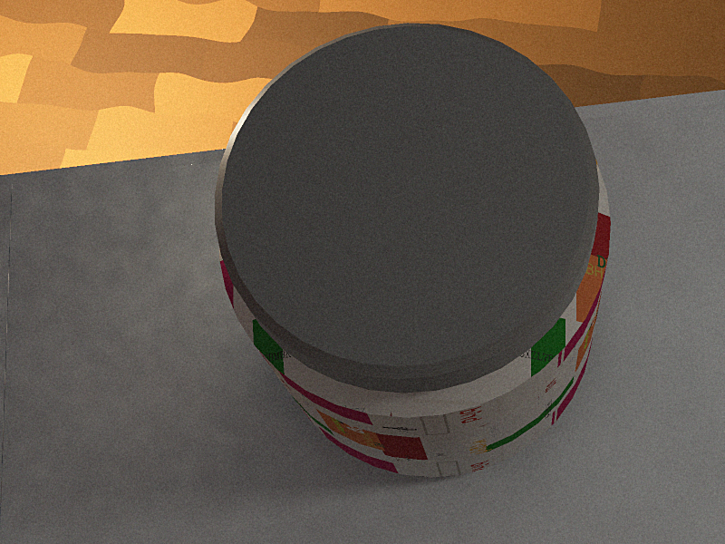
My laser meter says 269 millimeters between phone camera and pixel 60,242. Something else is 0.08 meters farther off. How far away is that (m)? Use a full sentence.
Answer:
Going by the figure you gave, it's 0.349 meters.
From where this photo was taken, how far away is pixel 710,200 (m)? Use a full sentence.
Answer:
Along the camera's viewing axis, pixel 710,200 is 0.254 meters out.
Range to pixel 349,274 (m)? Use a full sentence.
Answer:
The distance from the camera to pixel 349,274 is 0.181 meters.
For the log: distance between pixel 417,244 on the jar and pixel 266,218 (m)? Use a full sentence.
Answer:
A string stretched from pixel 417,244 on the jar to pixel 266,218 would measure 0.024 meters.
